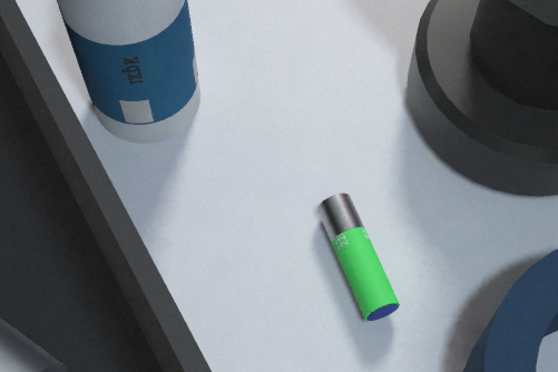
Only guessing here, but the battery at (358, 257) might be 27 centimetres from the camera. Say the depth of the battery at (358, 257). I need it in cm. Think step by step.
Real size ≈ 5.2 cm
Opposite edges: (330, 196), (384, 317)
Size in the image = √((384 - 330)² + (317 - 196)²) = 133 px
Focal length ≈ 900 px
Distance = focal length × real size / size in the image = 900 × 5.2 / 133 = 35.2 cm
